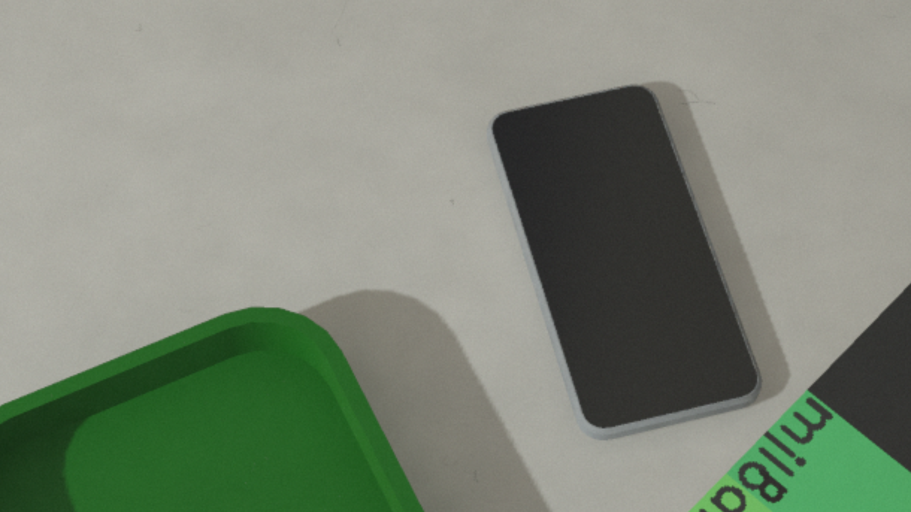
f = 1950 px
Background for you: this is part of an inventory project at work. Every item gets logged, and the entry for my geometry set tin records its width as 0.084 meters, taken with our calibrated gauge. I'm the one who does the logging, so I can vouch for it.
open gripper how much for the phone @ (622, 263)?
The phone @ (622, 263) measures 0.072 meters across.

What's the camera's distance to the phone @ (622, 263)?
Measured from the camera, the phone @ (622, 263) is 0.759 meters away.

